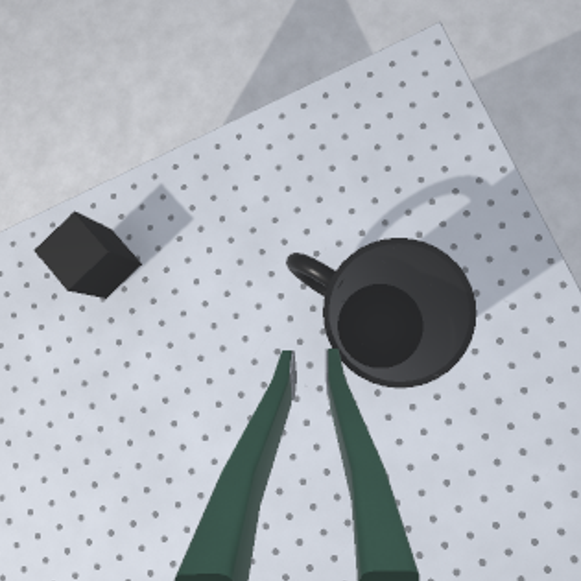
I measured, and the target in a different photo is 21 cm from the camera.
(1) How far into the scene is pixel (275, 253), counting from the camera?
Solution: Roughly 29.6 cm
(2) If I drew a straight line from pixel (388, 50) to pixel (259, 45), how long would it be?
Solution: Roughly 104 cm
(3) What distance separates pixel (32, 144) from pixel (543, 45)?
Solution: Roughly 158.6 cm
